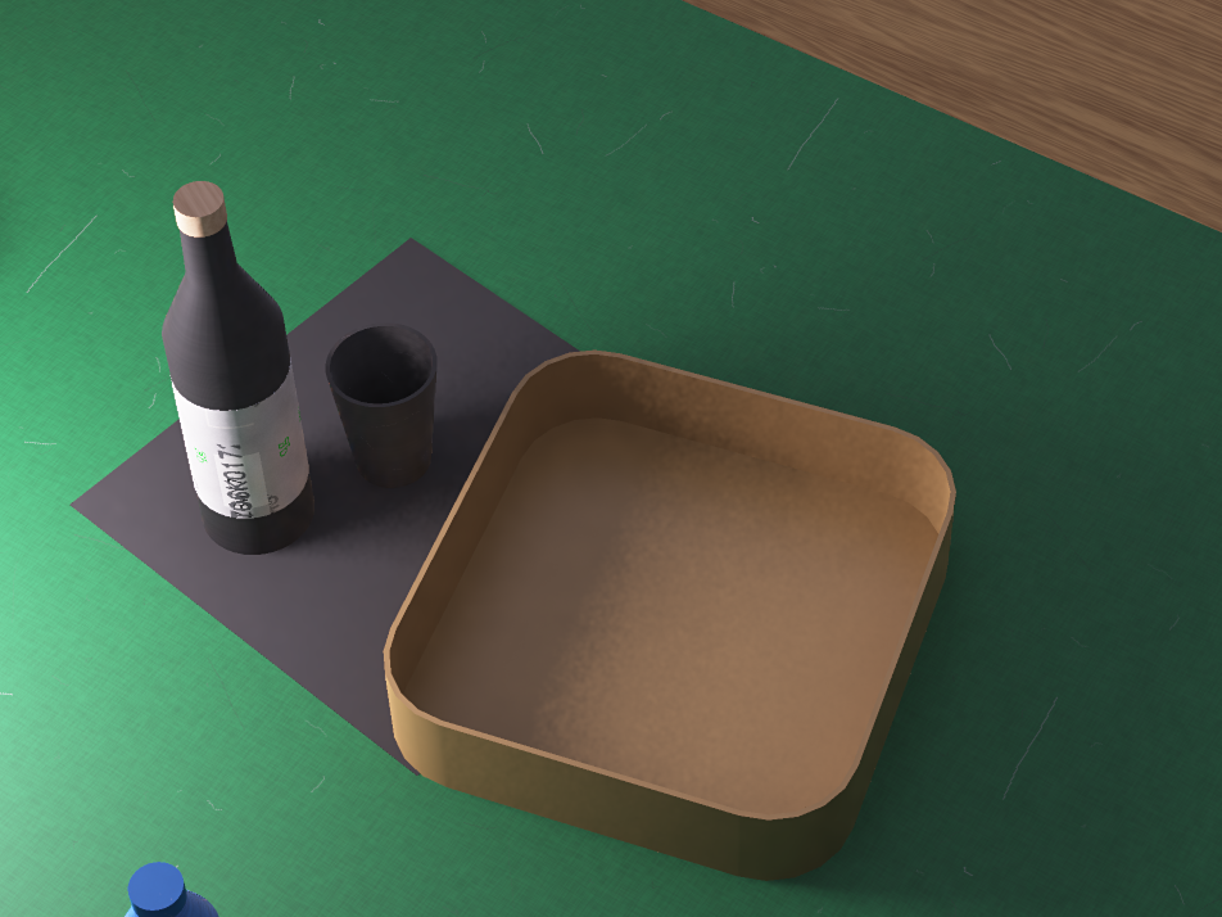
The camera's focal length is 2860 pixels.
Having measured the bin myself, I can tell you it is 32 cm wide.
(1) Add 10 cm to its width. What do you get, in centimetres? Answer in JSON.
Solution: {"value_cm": 42}
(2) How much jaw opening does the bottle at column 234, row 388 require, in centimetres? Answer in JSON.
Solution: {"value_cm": 7}
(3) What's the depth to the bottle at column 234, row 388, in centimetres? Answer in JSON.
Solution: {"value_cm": 180}
